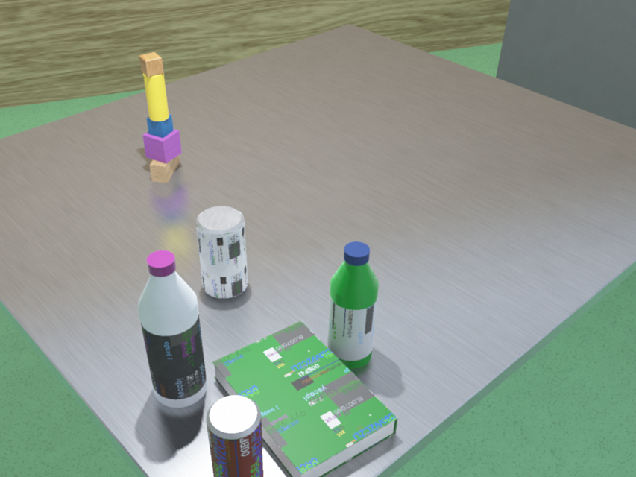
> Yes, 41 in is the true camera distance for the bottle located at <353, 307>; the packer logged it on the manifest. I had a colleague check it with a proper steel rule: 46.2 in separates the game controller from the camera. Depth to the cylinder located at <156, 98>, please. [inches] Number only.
57.9
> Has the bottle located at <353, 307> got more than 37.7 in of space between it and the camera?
yes
